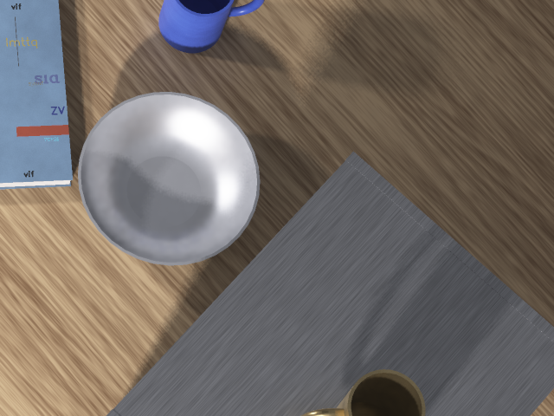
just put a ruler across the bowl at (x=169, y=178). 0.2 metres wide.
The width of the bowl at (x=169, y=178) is 0.2 metres.
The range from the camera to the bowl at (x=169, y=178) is 2.9 metres.
